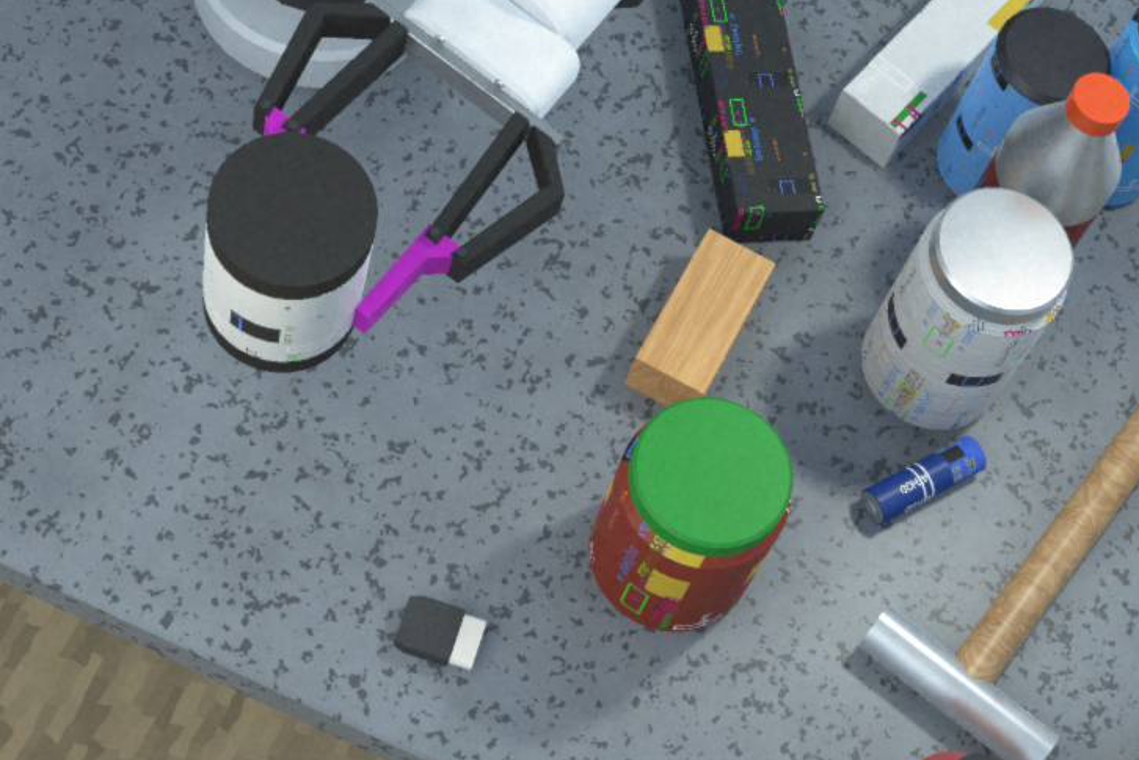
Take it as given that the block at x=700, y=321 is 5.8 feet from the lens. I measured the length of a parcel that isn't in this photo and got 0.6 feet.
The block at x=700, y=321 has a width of 0.2 feet.
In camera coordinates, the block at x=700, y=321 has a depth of 5.8 feet.
